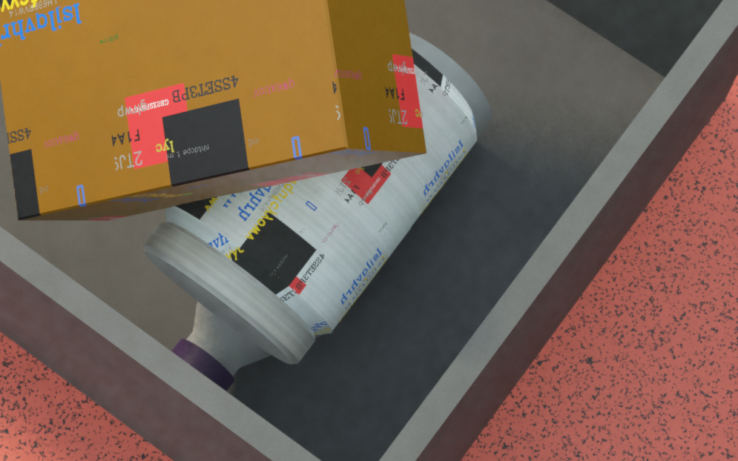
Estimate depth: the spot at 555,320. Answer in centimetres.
81.4cm
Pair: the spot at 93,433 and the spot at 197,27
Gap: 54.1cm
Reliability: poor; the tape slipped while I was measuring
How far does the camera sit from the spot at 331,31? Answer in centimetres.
62cm
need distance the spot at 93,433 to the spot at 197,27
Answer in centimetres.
25.3cm
